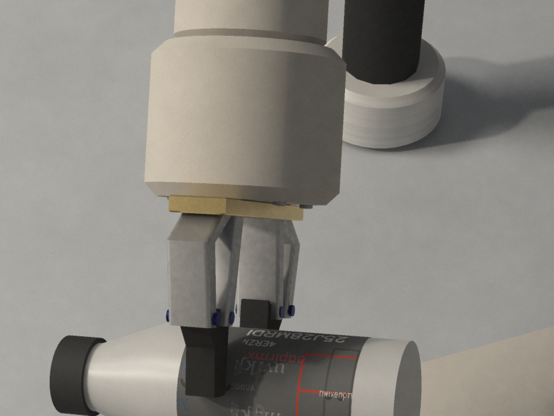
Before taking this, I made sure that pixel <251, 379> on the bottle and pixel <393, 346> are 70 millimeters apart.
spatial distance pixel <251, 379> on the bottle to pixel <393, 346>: 70 millimeters.
